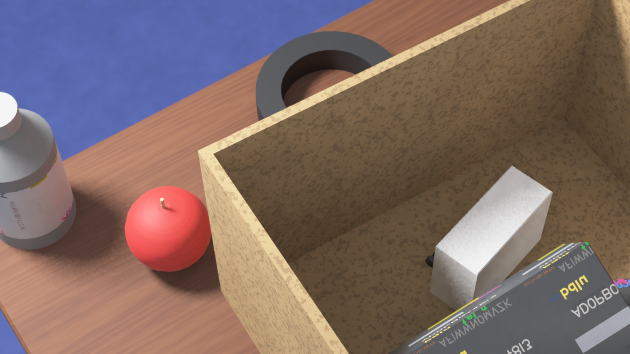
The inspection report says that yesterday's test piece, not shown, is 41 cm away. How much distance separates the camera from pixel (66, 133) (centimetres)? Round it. about 205 cm
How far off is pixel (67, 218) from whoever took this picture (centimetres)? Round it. about 86 cm
